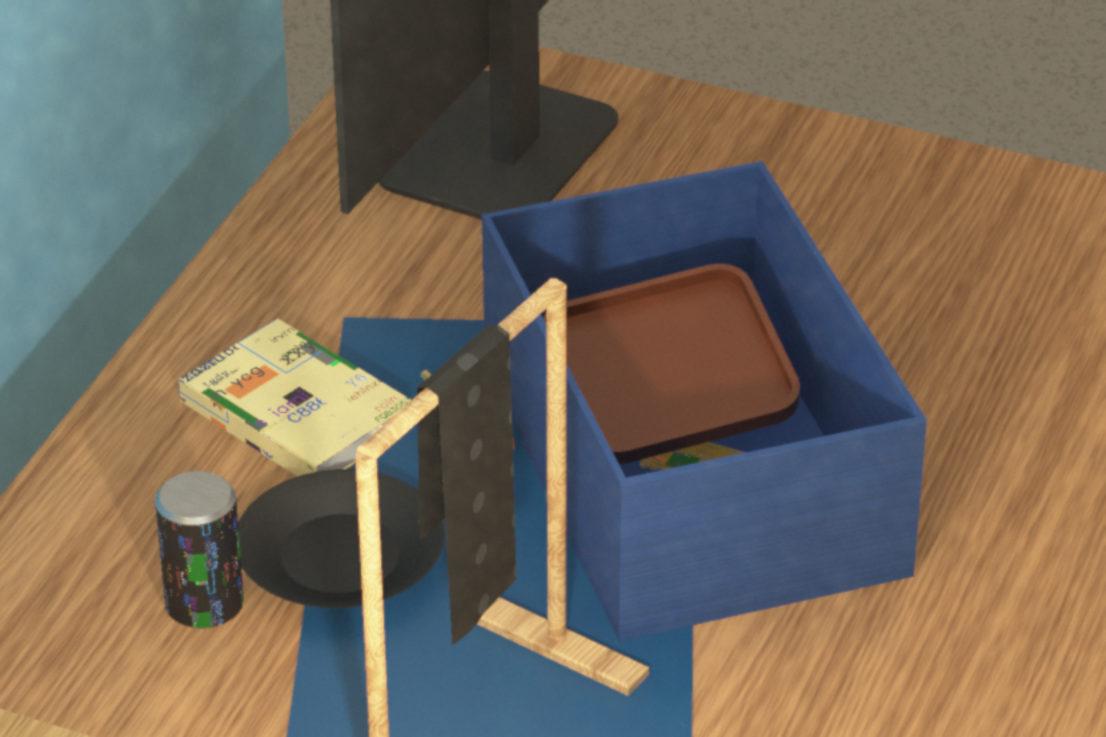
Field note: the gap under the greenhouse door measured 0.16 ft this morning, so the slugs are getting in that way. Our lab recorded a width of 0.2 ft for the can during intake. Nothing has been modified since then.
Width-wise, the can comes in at 0.2 ft.
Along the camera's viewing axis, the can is 9 ft out.
